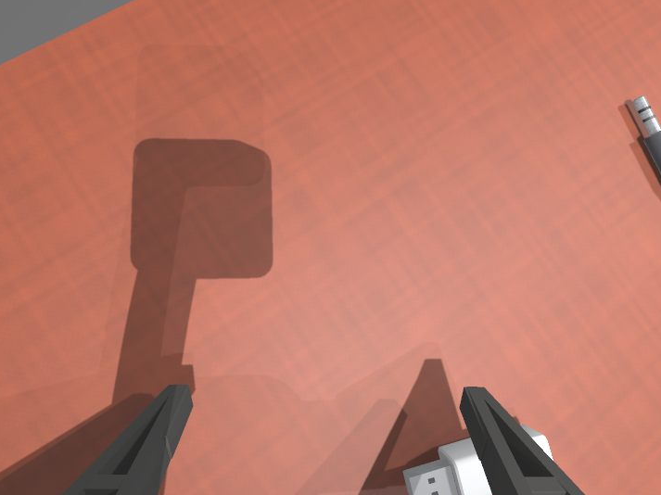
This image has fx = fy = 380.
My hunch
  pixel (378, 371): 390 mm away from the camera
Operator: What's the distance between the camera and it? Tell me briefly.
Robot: Depth: 113 mm.
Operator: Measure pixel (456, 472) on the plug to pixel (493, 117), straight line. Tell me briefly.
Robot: Close to 110 mm.
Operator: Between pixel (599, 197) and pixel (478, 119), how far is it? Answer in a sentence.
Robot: It comes to 49 mm.
